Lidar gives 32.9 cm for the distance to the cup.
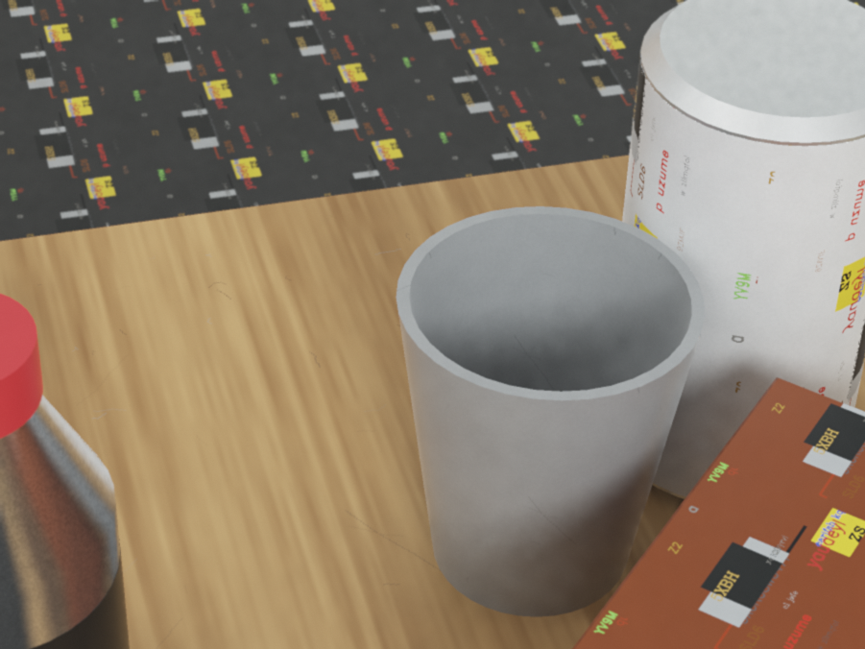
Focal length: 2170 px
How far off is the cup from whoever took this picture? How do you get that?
Depth = 32.9 cm (as stated)
No estimate is needed, so the answer is 32.9 cm.
